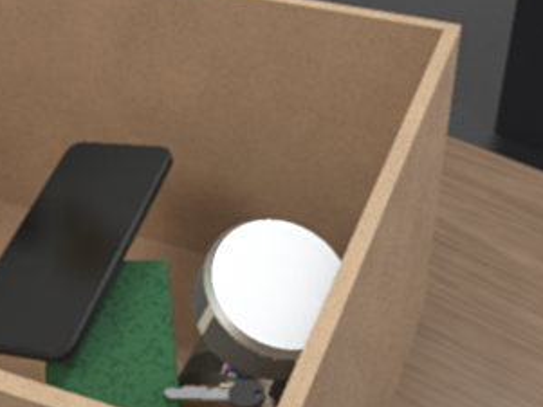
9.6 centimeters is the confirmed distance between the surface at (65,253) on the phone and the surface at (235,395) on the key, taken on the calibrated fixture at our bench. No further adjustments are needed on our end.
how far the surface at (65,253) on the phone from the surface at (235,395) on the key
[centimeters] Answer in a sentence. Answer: Measured in 3D, the distance from the surface at (65,253) on the phone to the surface at (235,395) on the key is 9.6 centimeters.
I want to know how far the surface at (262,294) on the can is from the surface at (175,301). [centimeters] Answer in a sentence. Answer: Taking depth into account, the surface at (262,294) on the can and the surface at (175,301) are 13.5 centimeters apart.
